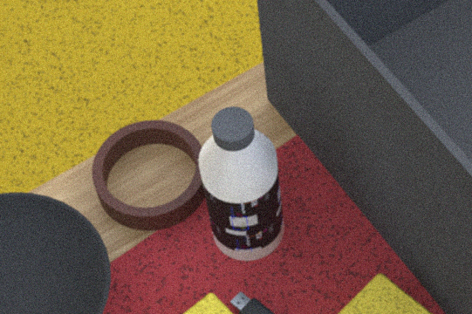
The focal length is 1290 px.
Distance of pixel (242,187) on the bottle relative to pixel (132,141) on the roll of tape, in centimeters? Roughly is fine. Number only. 18
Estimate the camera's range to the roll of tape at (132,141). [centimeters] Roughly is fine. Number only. 108
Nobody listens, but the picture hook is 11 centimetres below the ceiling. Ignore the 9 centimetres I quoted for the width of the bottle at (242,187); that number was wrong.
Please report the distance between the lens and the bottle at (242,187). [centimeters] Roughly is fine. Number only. 94
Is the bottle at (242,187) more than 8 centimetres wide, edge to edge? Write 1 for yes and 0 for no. 0
